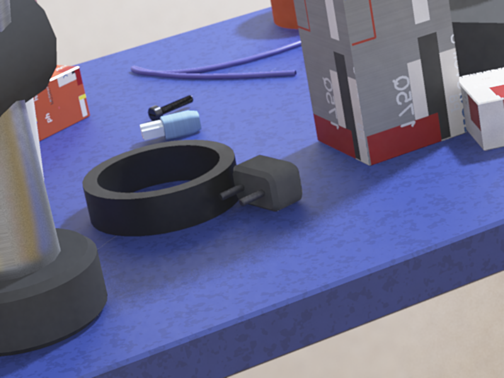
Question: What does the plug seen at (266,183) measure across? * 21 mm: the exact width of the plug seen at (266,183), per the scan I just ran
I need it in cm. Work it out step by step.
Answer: Actual size ≈ 2.1 cm (from the question)
So the width is 2.1 cm.
